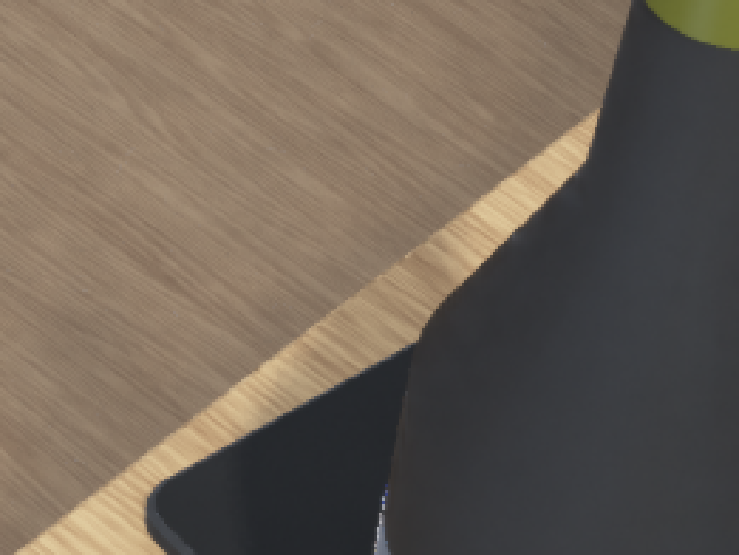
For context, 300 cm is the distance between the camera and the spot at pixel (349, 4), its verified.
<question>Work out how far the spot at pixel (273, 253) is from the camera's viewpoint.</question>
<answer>277.7 cm</answer>
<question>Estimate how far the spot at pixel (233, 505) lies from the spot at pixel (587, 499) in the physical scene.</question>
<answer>31 cm</answer>
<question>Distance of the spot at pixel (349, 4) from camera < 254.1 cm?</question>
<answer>Nope</answer>
